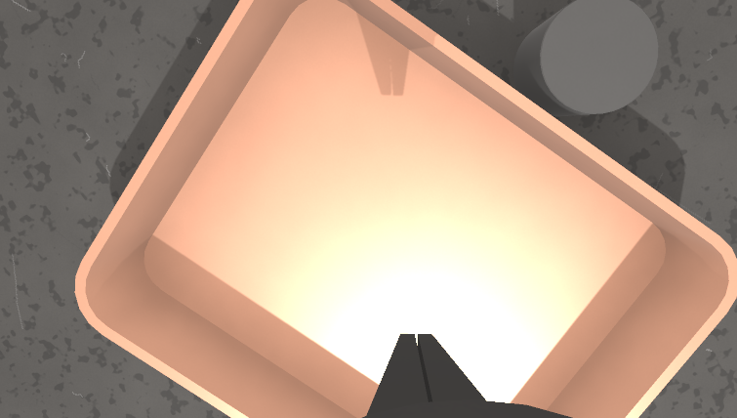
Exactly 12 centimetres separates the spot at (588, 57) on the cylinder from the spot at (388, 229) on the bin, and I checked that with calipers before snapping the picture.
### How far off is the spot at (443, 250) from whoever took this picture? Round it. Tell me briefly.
Depth: 25 centimetres.

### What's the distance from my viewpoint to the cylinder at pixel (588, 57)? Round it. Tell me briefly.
19 centimetres.

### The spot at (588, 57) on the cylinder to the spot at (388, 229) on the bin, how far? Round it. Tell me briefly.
I get 12 centimetres.

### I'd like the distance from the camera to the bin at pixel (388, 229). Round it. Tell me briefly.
25 centimetres.

